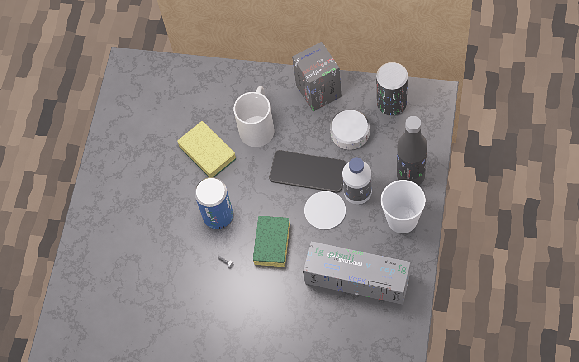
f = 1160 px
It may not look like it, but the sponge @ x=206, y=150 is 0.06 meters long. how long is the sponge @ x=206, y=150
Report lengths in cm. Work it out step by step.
Physical size: about 6.0 cm (your figure)
There's nothing to calculate: the length is 6.0 cm.
